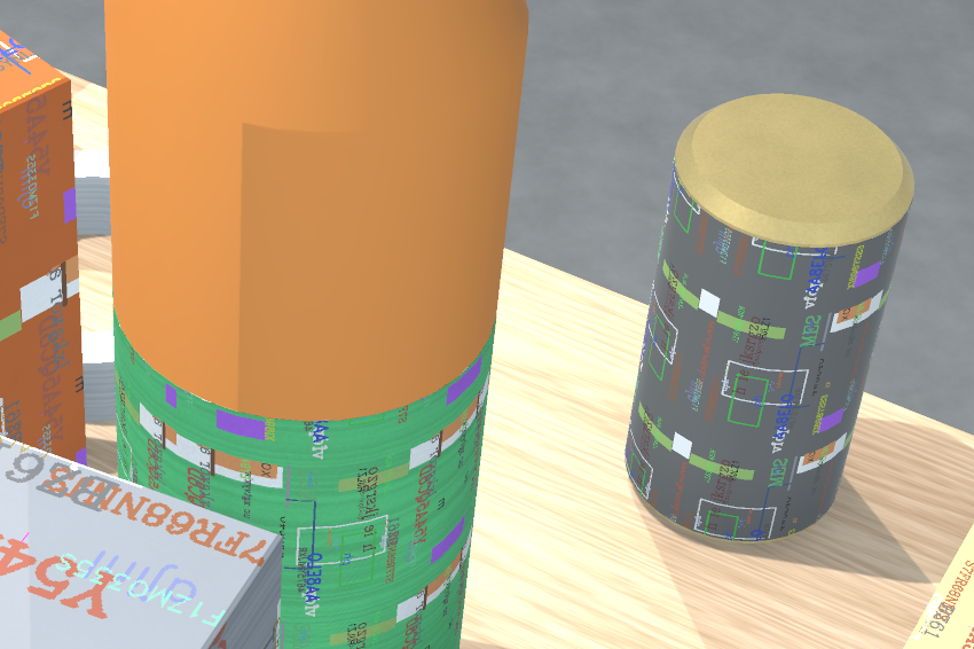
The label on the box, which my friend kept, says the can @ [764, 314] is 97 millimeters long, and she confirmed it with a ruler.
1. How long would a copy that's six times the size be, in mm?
582 millimeters.
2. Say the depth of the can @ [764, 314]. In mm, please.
491 millimeters.
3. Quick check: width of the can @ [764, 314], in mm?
47 millimeters.
